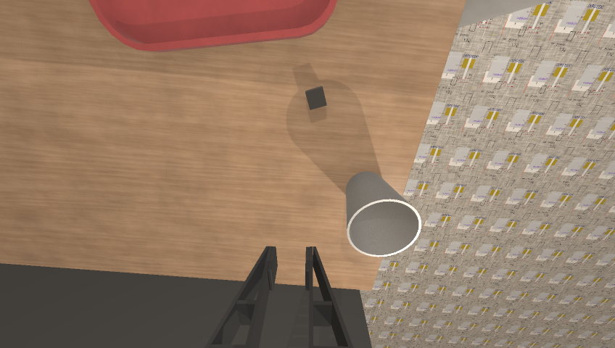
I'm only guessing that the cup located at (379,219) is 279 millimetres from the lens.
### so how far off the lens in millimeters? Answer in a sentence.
The camera sees the cup located at (379,219) at a depth of 336 millimetres.

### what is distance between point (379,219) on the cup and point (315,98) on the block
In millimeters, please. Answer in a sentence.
The straight-line distance between point (379,219) on the cup and point (315,98) on the block is 207 millimetres.

